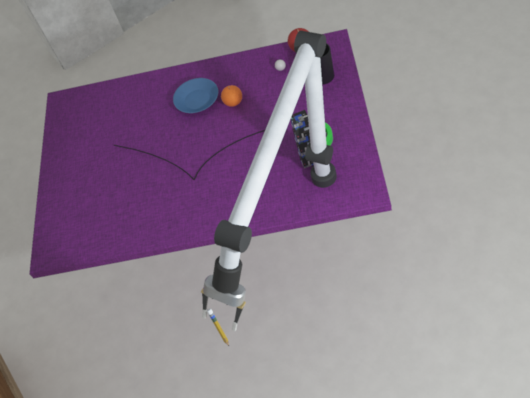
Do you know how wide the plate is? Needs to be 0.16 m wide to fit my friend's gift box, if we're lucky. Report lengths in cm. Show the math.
Distance from the camera ≈ 222.4 cm
Endpoints: (173, 95), (216, 95)
Apparent size = 216 - 173 = 43 px
Focal length ≈ 720 px
Real size = distance from the camera · apparent size / focal length = 222.4 · 43 / 720 = 13.3 cm
